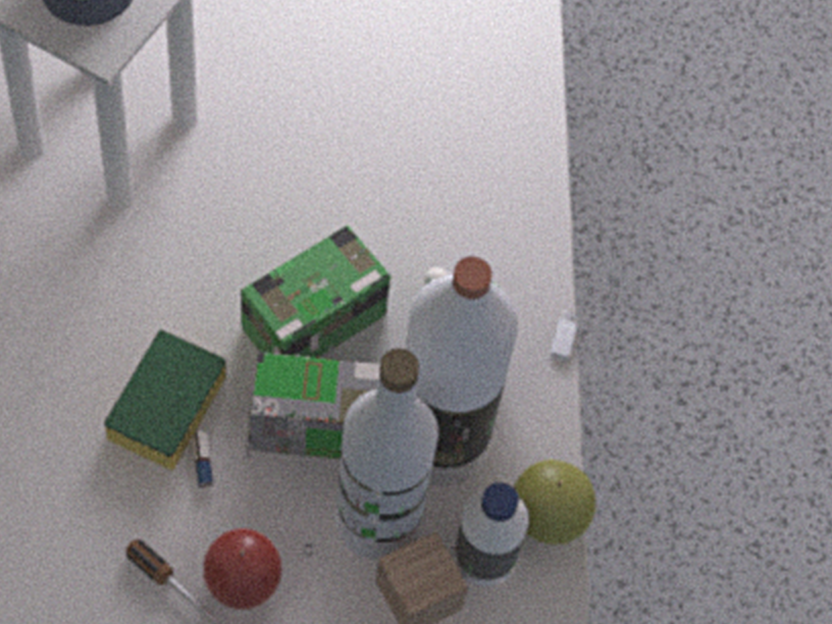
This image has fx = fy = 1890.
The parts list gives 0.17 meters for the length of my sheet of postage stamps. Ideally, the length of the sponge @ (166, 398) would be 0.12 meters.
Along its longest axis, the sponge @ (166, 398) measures 0.11 meters.
